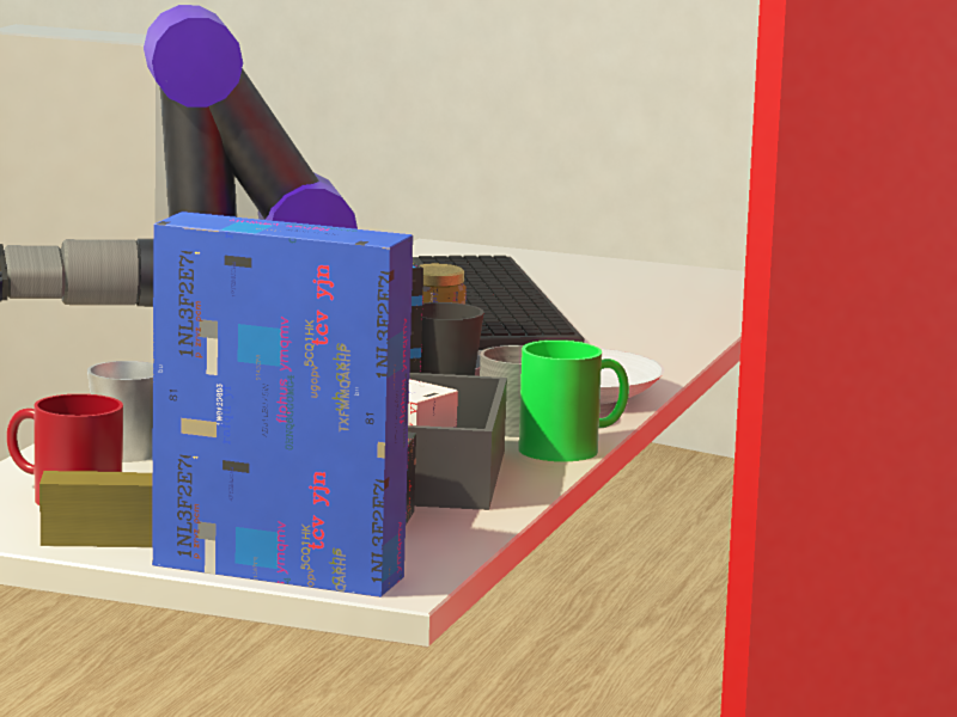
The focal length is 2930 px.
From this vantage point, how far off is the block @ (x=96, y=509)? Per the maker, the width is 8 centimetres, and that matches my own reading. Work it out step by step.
Real size ≈ 8.0 cm, as given
Opposite edges: (96, 472), (96, 546)
Apparent size = 546 − 472 = 74 px
Distance = focal length × real size ÷ apparent size = 2930 × 8.0 ÷ 74 = 316.8 cm
